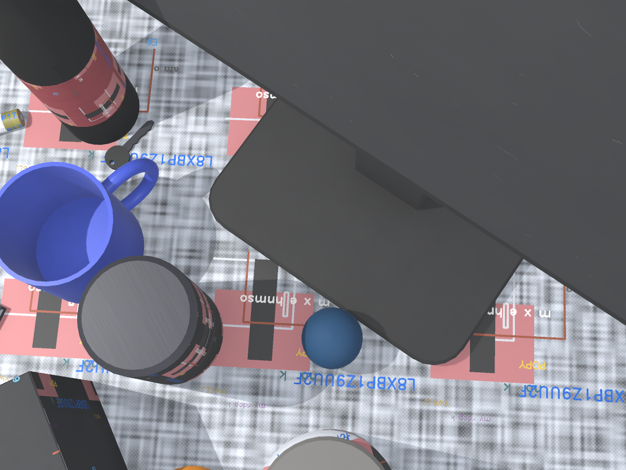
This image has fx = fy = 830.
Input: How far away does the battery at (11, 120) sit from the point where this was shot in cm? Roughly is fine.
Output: 64 cm
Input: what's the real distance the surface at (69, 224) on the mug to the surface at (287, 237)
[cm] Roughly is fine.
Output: 17 cm
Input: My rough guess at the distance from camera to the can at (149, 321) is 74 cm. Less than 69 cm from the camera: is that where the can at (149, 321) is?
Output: yes
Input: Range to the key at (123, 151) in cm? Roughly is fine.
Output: 64 cm
